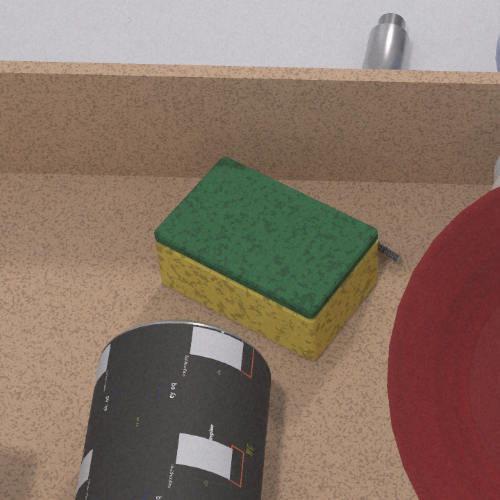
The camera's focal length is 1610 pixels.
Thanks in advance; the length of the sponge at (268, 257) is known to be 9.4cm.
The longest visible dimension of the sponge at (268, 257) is 9.4cm.
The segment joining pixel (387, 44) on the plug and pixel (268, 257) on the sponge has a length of 16.5cm.
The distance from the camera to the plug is 82.6cm.
